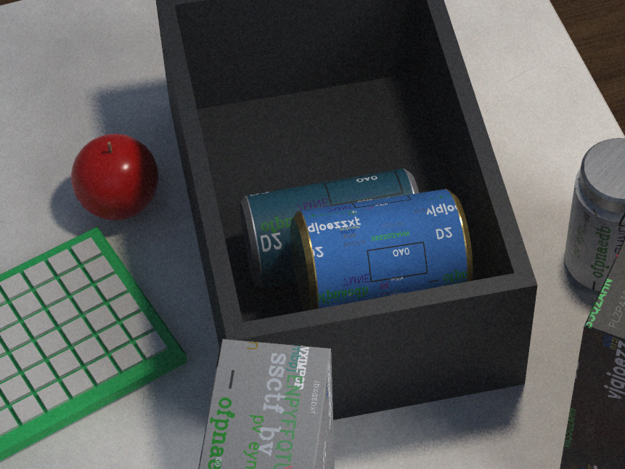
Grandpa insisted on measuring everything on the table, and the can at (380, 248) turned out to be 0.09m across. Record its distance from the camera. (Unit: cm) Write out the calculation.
Real size = 9.0 cm (your figure)
Endpoints: (372, 199), (389, 295)
Size in pixels = √((389 - 372)² + (295 - 199)²) = 97 px
Focal length ≈ 1900 px
Depth = focal length · real size / size in pixels = 1900 · 9.0 / 97 = 176.3 cm
